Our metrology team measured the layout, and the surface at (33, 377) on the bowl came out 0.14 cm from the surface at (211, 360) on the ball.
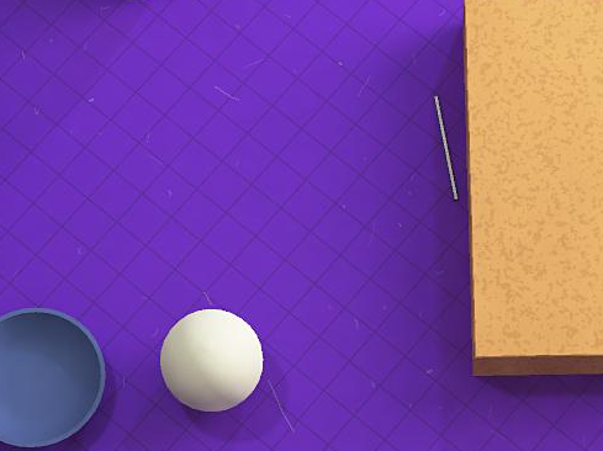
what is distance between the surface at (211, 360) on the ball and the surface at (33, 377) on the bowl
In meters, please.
Roughly 0.14 m. The 0.14 cm figure must have the wrong number or unit.
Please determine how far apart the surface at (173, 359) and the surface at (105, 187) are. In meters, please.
around 0.16 m
